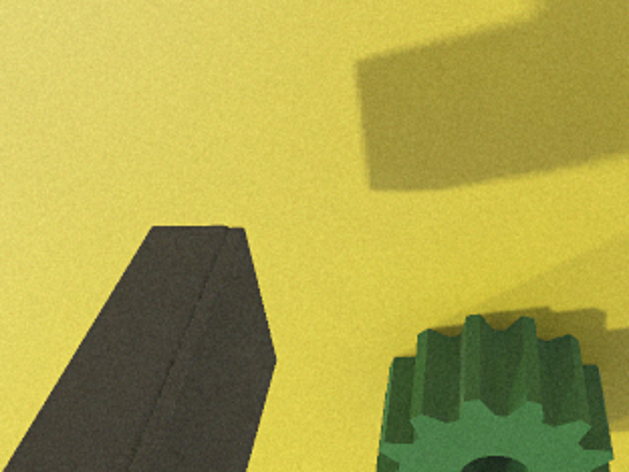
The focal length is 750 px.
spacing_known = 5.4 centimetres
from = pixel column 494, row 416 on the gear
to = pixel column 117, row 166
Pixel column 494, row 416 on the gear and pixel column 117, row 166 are 5.4 centimetres apart.
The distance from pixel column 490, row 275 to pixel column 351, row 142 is 2.6 centimetres.
